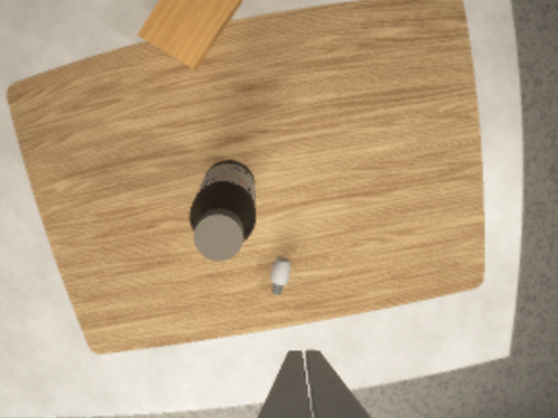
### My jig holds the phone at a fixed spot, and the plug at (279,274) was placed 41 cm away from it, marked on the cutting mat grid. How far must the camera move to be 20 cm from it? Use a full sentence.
That would be 21 cm.

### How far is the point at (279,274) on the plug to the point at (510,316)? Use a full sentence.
The straight-line distance between the point at (279,274) on the plug and the point at (510,316) is 27.2 cm.

